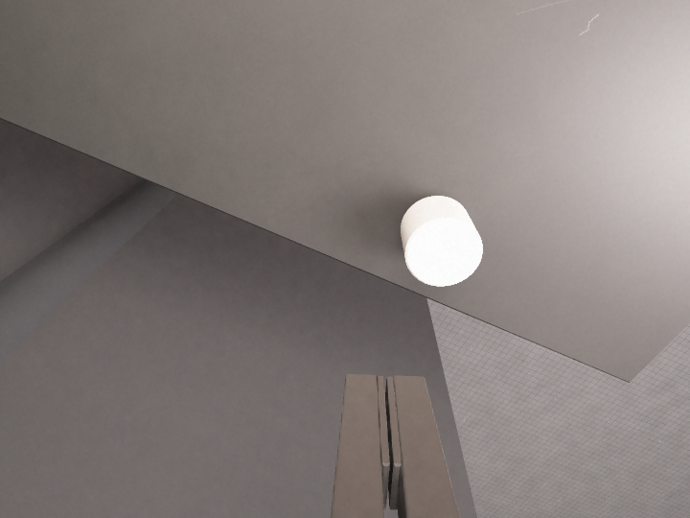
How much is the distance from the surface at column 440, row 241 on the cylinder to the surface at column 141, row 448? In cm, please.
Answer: Approx. 35 centimeters.
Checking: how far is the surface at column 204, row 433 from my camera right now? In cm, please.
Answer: Approx. 47 centimeters.
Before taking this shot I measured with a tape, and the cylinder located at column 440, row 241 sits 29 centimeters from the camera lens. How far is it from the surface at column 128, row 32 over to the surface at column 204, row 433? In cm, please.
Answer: Approx. 37 centimeters.
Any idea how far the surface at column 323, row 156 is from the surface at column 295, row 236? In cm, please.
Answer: Approx. 6 centimeters.
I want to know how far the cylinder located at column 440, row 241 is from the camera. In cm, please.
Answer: 29 centimeters.
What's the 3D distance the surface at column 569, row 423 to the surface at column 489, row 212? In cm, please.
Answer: Approx. 140 centimeters.
